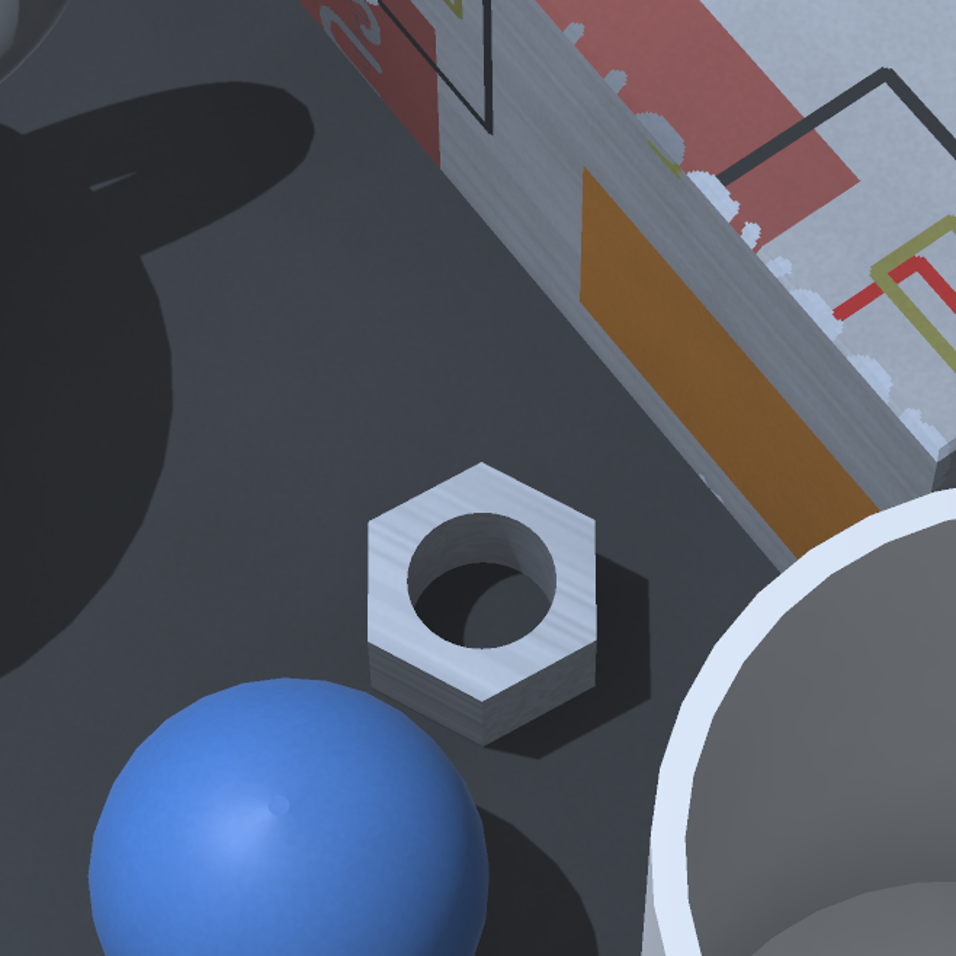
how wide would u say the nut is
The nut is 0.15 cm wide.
About 2.5 cm, going by the photo. Is 0.15 cm a typo?
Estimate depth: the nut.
47.6 cm.
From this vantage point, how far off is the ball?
42.3 cm.
